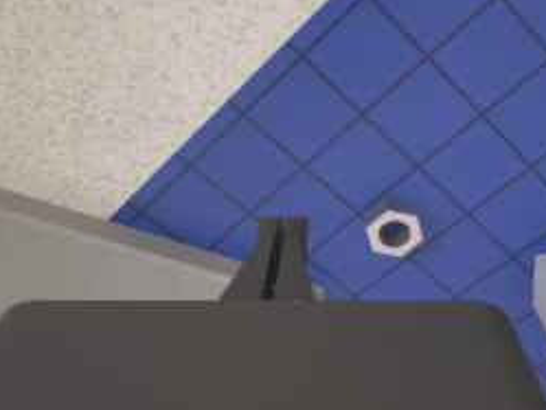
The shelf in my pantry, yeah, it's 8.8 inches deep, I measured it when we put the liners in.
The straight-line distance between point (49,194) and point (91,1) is 4.2 inches.
